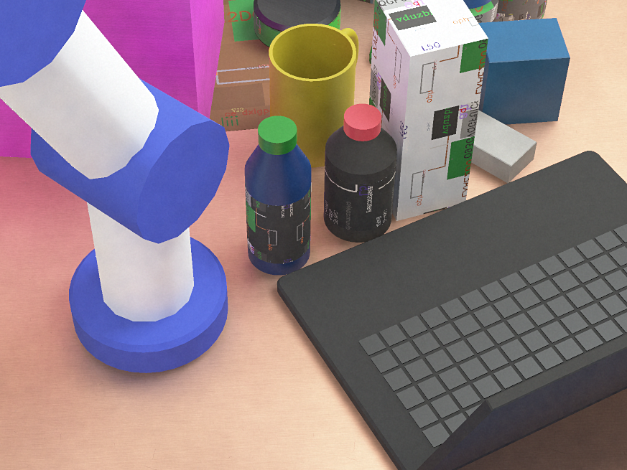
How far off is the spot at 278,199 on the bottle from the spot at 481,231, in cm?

19.3 cm or so.

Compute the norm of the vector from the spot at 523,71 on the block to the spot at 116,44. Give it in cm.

It's about 36 cm.

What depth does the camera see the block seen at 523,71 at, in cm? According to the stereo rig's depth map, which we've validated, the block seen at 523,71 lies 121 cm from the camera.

It's 121 cm, as stated.

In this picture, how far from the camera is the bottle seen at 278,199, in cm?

106.8 cm.

